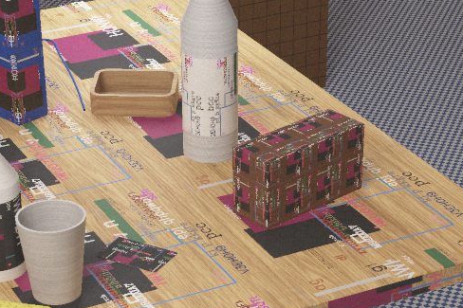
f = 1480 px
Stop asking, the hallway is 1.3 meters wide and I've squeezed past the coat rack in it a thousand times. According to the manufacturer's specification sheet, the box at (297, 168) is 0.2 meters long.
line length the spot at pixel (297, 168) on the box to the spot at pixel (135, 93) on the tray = 0.5 meters
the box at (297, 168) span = 0.2 meters
